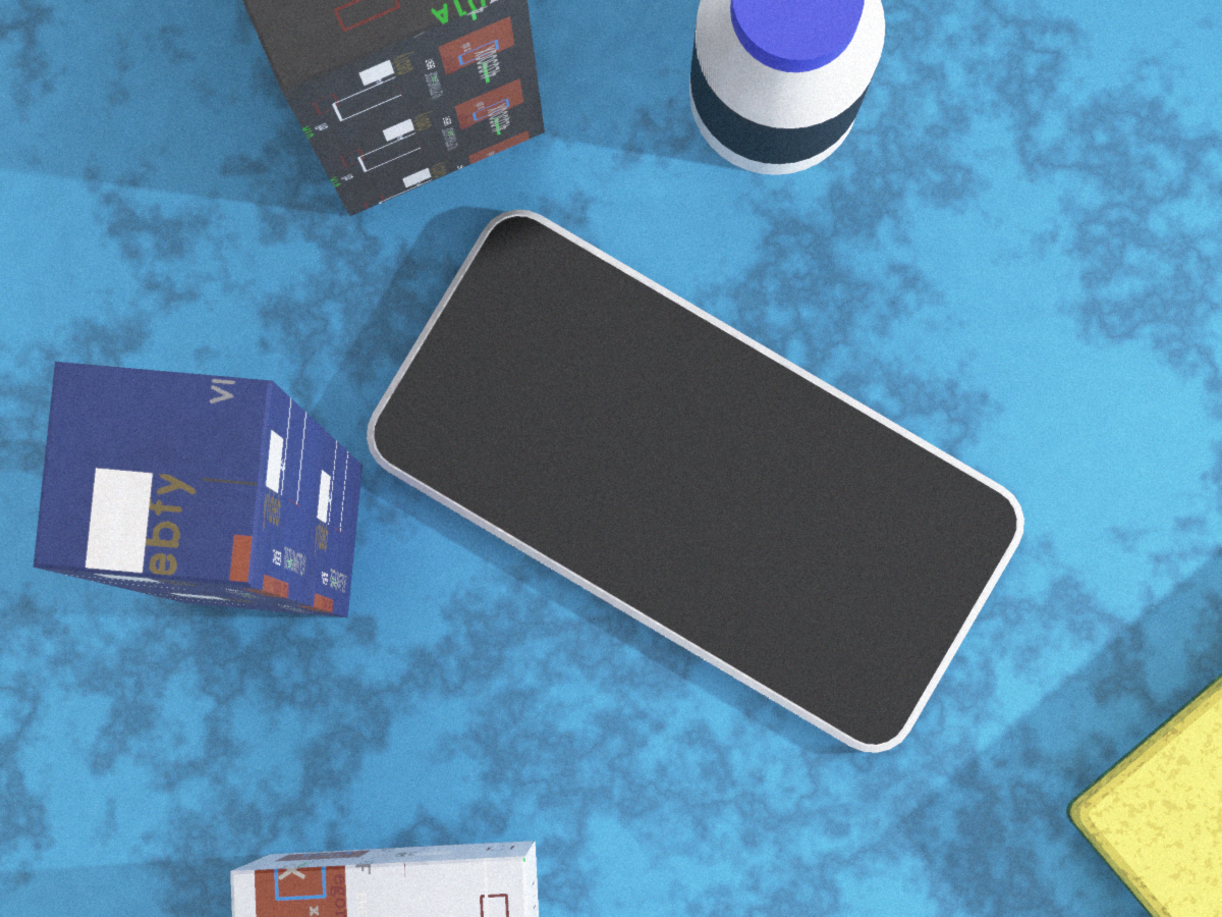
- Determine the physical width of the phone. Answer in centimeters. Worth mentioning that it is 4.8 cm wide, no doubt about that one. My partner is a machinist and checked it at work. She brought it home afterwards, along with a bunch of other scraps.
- 4.8 cm.
